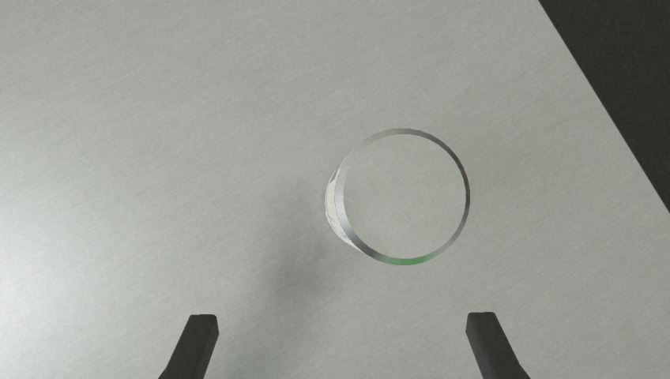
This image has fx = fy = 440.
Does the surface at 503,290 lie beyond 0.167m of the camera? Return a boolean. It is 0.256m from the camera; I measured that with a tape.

True

